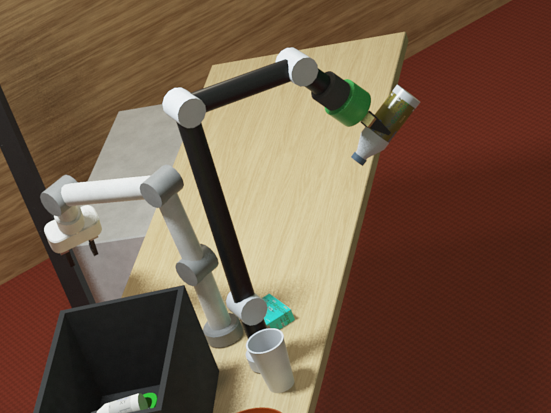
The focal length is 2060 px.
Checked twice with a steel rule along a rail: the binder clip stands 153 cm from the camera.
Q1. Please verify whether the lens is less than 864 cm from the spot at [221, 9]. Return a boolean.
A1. true

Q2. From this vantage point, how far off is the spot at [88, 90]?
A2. 630 cm

